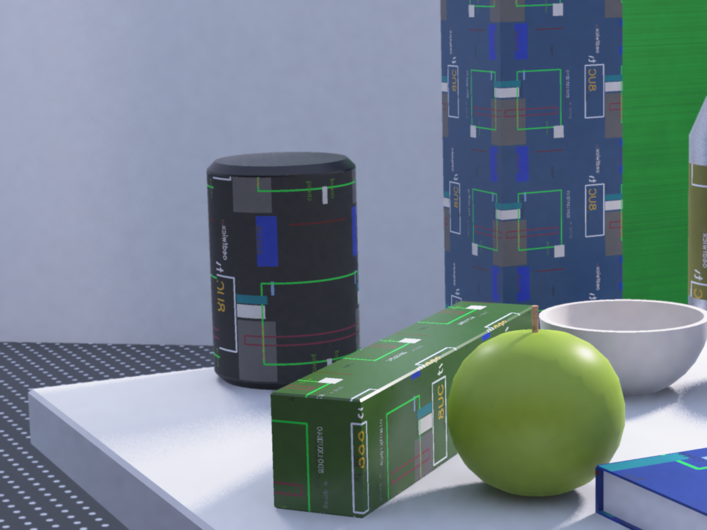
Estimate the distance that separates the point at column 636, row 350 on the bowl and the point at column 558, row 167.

5.2 inches

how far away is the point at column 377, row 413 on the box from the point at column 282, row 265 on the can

7.9 inches

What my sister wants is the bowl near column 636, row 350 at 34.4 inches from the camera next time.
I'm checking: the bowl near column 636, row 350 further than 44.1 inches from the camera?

no

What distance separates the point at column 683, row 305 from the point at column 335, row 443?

10.8 inches

